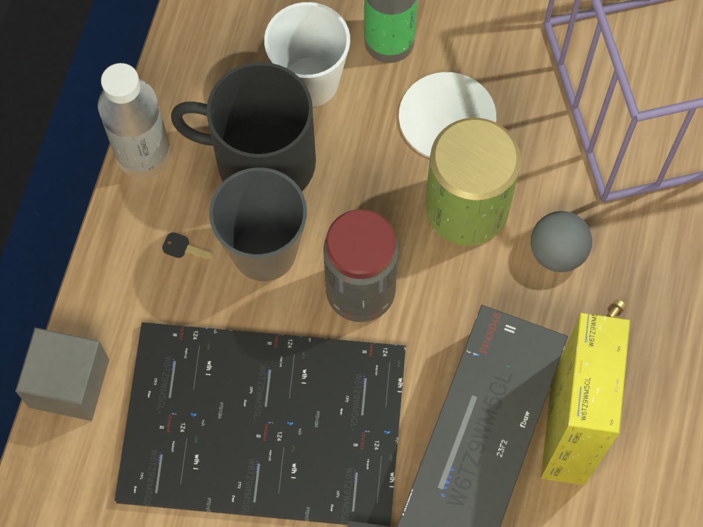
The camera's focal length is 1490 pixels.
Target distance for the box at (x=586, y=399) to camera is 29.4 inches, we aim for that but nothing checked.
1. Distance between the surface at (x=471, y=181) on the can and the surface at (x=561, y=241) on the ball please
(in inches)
4 inches
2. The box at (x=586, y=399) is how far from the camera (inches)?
42.1 inches
